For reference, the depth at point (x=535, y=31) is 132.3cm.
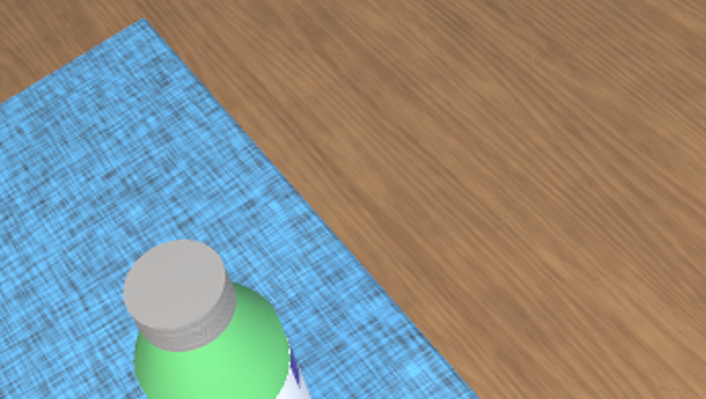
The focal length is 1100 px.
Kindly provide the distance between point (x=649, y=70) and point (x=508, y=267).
29.5cm

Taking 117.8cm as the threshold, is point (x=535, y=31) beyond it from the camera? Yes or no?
yes

